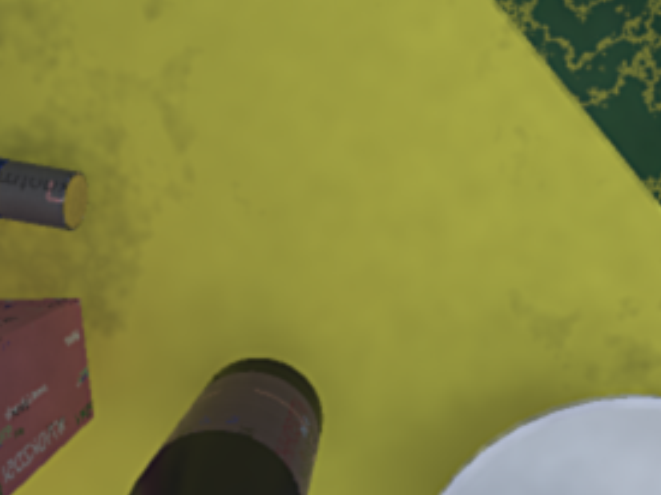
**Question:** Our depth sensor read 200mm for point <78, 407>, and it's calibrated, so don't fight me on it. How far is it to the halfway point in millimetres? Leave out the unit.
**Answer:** 100

